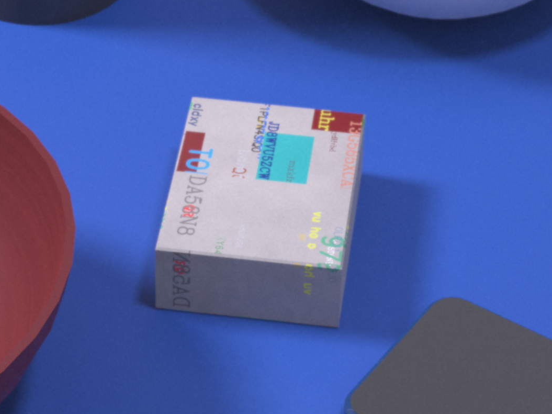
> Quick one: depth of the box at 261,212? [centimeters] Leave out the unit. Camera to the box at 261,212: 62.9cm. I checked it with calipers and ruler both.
62.9
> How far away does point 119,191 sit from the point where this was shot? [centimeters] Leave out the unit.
66.8
